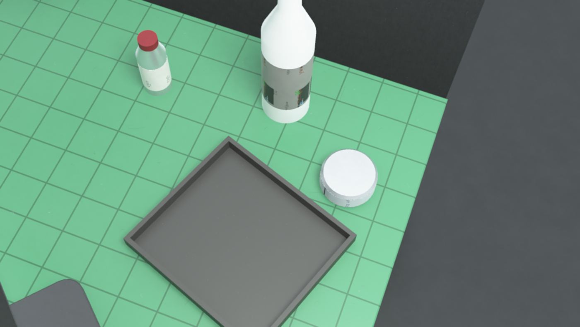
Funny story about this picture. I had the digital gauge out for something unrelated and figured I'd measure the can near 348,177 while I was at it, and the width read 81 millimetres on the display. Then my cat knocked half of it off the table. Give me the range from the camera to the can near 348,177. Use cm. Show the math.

Actual size = 8.1 cm (your figure)
Edges: (320, 170), (375, 184)
Size in pixels = sqrt((375 - 320)^2 + (184 - 170)^2) = 57 px
Focal length ≈ 740 px
Depth = focal length * actual size / size in pixels = 740 * 8.1 / 57 = 105.2 cm
